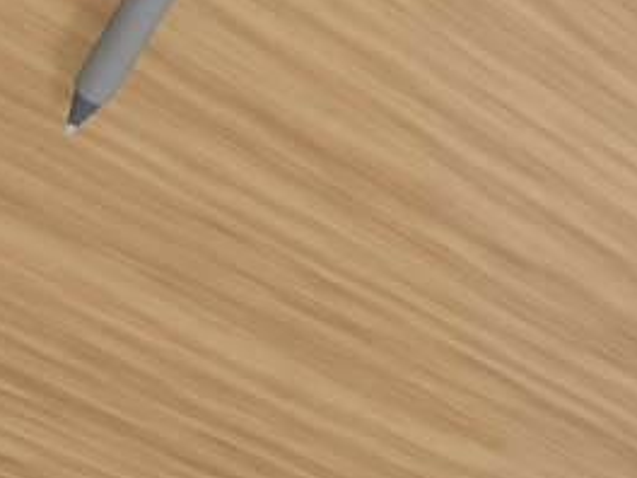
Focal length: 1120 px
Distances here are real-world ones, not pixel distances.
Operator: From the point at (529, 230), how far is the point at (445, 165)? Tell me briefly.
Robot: Approximately 0.051 m.
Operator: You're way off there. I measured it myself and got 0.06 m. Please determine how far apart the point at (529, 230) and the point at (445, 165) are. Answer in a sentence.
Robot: I get 0.06 m.
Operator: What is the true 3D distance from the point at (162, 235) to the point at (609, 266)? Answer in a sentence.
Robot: It comes to 0.214 m.
